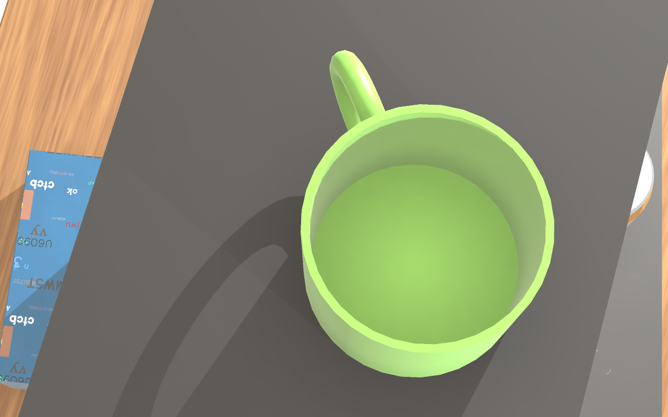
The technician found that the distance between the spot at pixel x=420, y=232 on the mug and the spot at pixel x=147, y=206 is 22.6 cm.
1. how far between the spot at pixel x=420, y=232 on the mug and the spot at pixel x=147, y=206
Taking depth into account, the spot at pixel x=420, y=232 on the mug and the spot at pixel x=147, y=206 are 22.6 cm apart.
